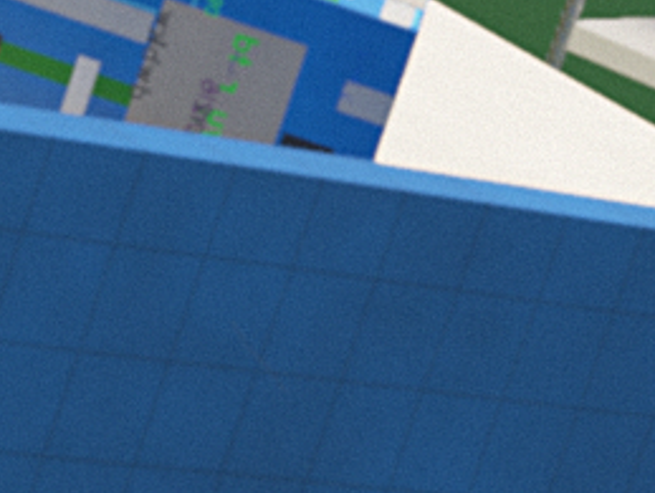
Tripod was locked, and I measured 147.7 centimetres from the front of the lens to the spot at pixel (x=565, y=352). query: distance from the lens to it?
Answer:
According to the information above, 147.7 centimetres.
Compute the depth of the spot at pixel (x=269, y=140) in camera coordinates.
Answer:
The camera is 214.6 centimetres from the spot at pixel (x=269, y=140).
